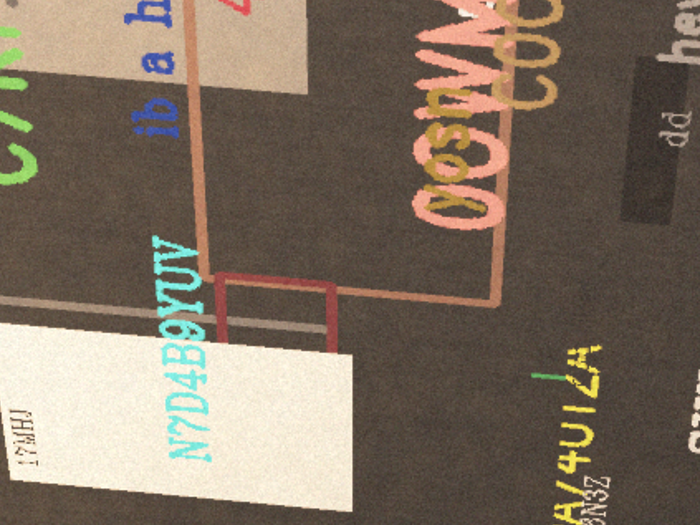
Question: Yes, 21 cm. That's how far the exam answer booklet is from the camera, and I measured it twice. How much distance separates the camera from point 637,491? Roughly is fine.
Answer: 45 cm.

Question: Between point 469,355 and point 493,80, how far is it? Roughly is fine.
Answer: 6 cm.

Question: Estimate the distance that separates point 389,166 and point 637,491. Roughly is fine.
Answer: 8 cm.

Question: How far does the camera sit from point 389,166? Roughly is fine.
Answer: 41 cm.

